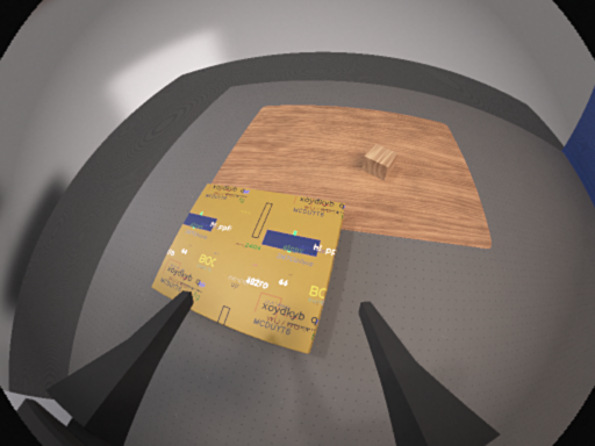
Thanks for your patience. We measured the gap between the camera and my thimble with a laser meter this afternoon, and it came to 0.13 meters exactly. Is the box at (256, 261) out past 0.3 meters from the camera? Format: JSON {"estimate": false}
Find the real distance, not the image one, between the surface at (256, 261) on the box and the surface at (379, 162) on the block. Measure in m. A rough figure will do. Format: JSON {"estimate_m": 0.2}
